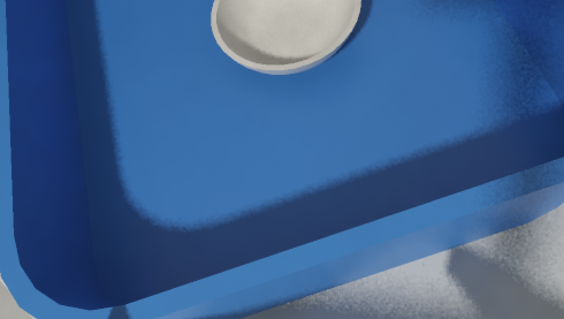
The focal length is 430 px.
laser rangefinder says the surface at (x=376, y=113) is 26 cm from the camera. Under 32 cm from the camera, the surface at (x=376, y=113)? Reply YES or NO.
YES
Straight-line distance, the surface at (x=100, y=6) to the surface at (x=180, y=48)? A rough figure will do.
8 cm
